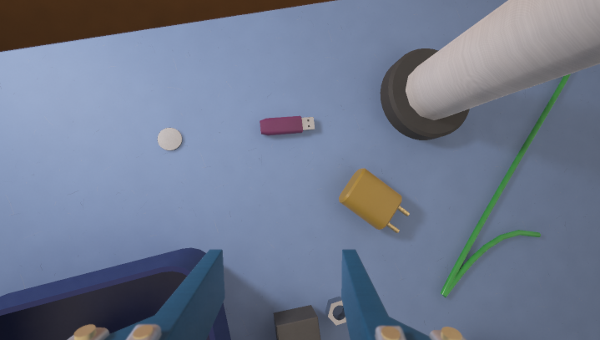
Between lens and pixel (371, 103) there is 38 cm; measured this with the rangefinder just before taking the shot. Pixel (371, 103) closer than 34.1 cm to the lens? No
